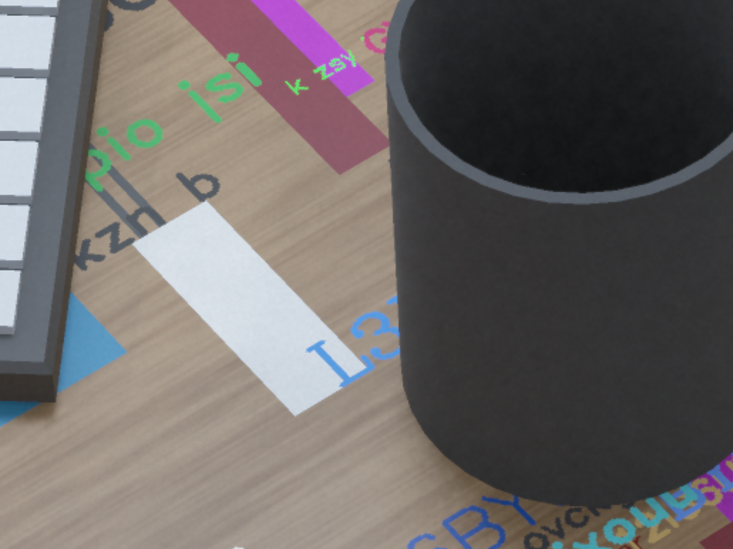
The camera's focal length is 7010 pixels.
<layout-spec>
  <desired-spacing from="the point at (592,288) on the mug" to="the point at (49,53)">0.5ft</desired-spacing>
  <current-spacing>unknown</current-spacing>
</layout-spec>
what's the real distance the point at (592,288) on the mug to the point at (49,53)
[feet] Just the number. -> 0.6
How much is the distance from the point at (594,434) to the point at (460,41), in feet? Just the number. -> 0.3
